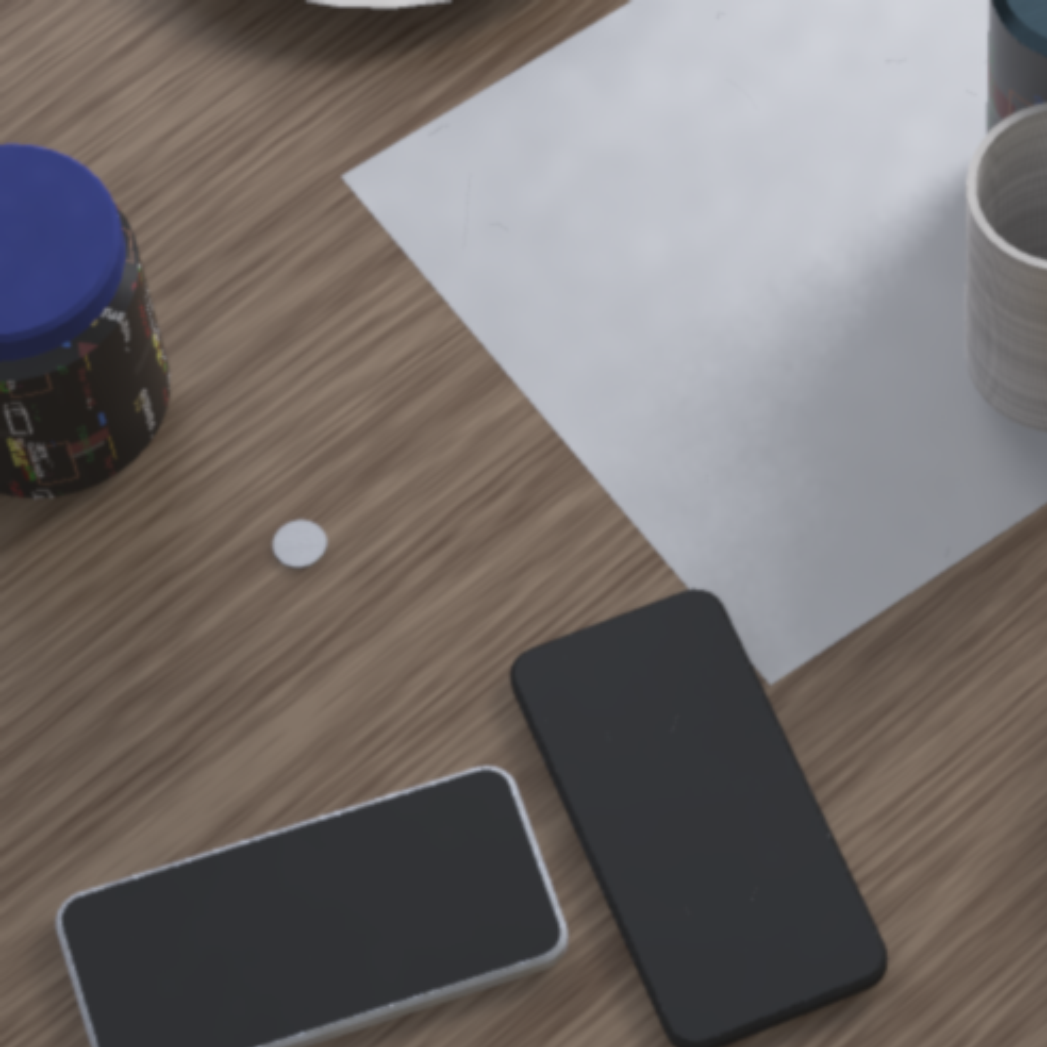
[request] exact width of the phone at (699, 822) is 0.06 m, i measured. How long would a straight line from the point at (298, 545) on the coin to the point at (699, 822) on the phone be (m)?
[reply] 0.14 m
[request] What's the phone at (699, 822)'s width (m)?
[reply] 0.06 m
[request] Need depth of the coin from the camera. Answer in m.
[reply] 1.27 m
